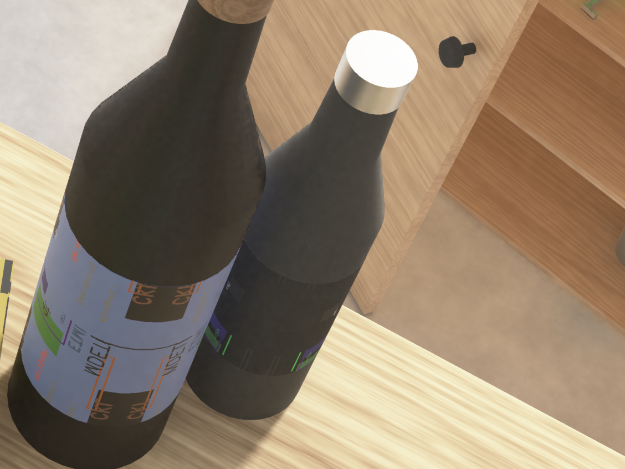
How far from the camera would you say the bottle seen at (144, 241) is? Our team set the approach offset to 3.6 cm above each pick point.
81.1 cm

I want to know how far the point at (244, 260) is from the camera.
90.8 cm

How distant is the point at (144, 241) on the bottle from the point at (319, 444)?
21.6 cm

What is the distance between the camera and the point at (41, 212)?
102.7 cm

